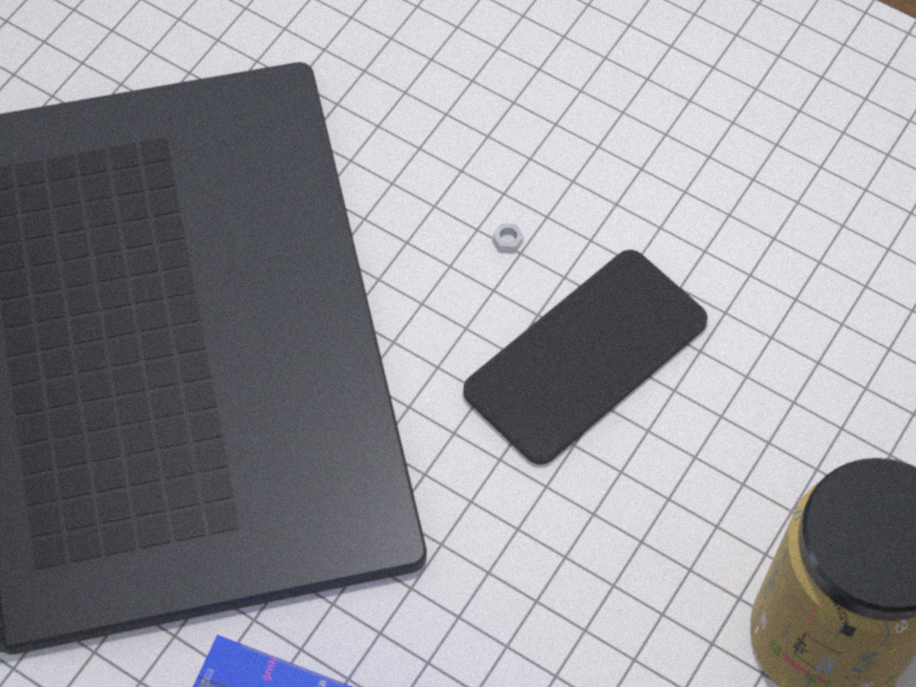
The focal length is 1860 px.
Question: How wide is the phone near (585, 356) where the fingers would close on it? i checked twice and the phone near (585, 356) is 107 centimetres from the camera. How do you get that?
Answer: Depth ≈ 107.0 cm (as stated)
Edges: (548, 312), (623, 399)
Span in pixels = √((623 - 548)² + (399 - 312)²) = 115 px
True span = depth × span in pixels / focal length = 107.0 × 115 / 1860 = 6.6 cm
